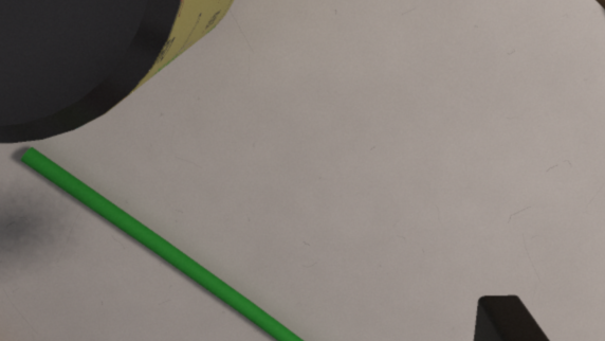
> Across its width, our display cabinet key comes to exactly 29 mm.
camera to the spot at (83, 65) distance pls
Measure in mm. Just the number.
88
